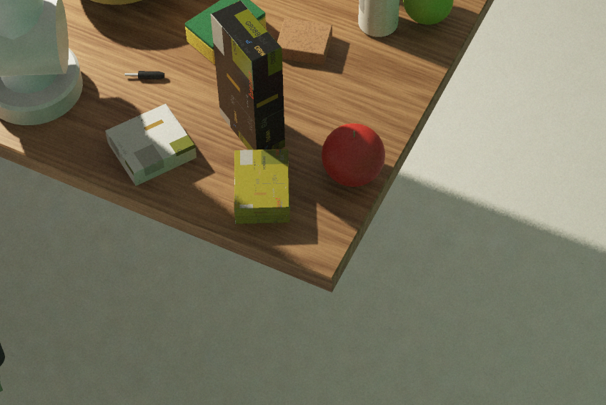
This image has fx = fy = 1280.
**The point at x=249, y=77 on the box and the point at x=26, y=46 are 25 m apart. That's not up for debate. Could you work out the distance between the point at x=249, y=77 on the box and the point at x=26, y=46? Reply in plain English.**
25 m can't be right. It looks like about 0.28 m.

